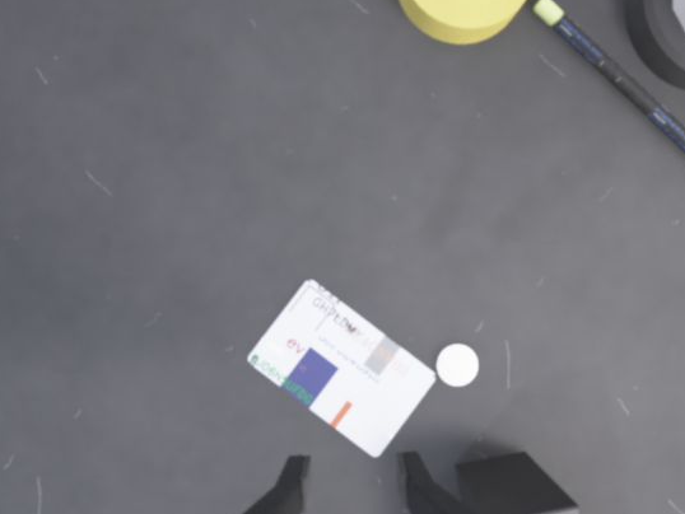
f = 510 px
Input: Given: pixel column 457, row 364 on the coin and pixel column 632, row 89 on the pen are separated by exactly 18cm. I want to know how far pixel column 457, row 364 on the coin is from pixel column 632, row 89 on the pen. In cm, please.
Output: 18cm
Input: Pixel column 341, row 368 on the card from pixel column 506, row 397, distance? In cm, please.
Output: approx. 9.2cm
